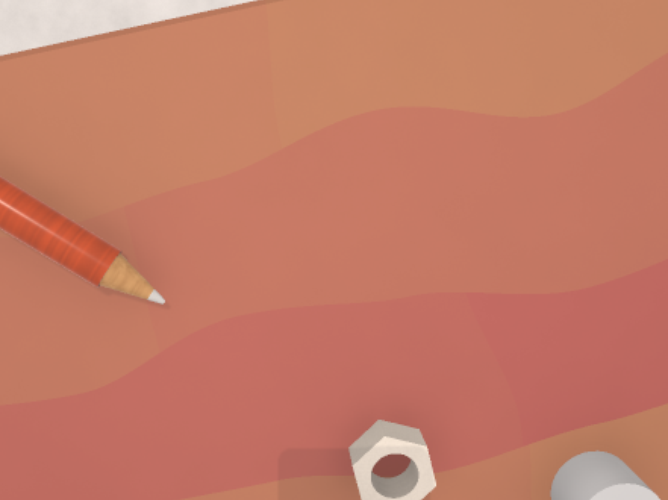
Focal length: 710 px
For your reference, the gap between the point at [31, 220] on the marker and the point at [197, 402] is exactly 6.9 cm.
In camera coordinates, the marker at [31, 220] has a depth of 18.1 cm.
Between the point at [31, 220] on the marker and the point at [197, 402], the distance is 6.9 cm.
